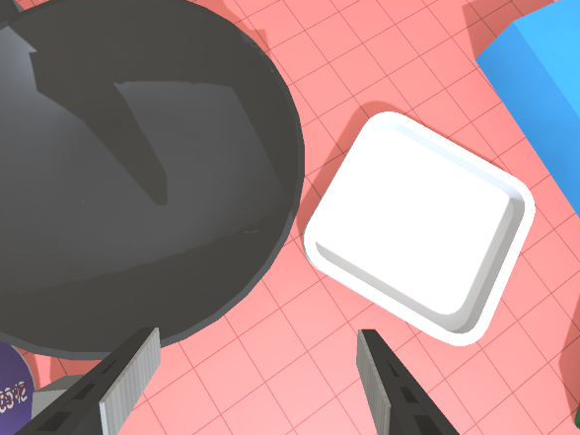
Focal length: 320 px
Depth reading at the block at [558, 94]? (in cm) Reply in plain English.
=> The block at [558, 94] sits about 16.6 centimetres away.
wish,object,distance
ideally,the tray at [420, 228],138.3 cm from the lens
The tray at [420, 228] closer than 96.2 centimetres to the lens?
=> Yep.
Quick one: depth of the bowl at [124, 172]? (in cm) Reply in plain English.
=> The depth is 17.1 centimetres.
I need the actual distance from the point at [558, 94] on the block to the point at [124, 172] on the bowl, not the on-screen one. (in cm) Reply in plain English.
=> Around 23.2 centimetres, point to point.
